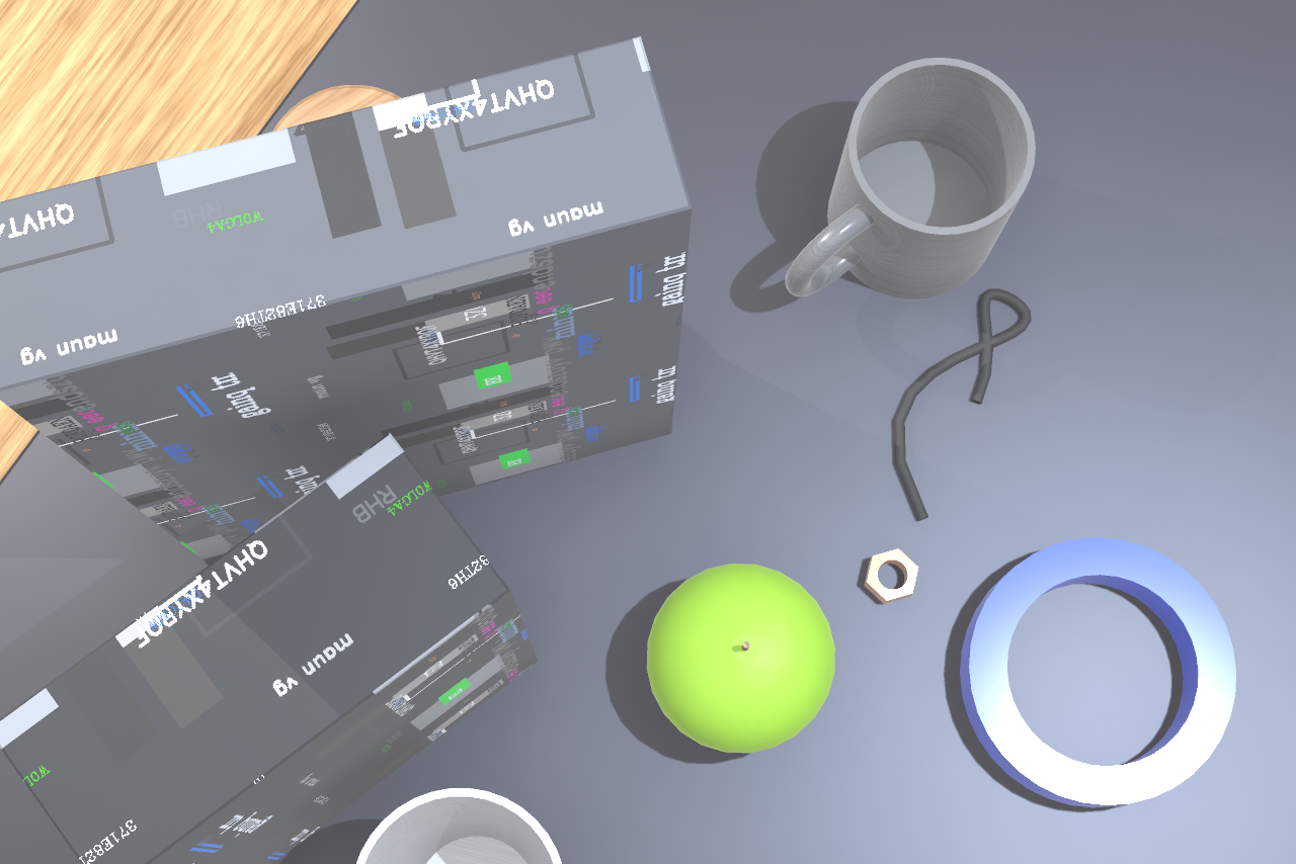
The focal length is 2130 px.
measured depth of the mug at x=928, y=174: 35.8 inches
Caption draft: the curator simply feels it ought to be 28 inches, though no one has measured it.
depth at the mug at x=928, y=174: 35.8 inches
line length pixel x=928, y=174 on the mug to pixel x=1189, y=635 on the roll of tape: 8.8 inches
